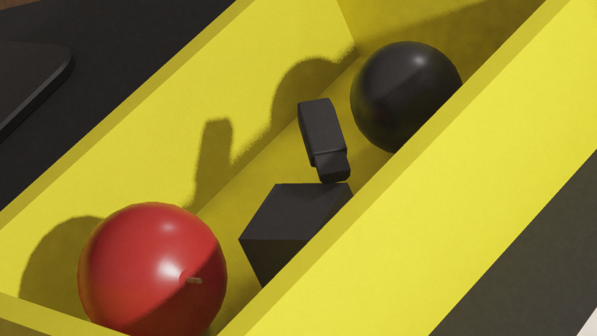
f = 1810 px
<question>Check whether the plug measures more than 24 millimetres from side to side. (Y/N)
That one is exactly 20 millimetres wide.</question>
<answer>N</answer>
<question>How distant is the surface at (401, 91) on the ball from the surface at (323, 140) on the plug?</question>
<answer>roughly 56 millimetres</answer>
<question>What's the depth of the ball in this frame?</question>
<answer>roughly 931 millimetres</answer>
